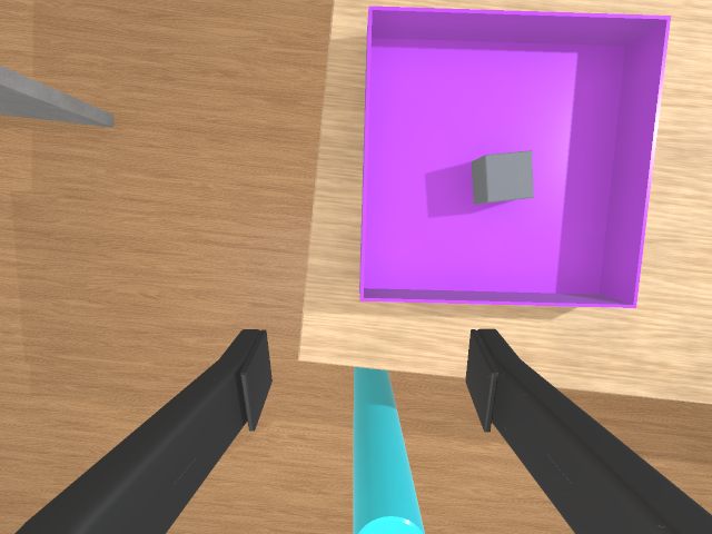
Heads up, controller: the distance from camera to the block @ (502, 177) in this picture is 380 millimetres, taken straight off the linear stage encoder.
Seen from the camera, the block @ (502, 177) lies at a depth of 380 millimetres.
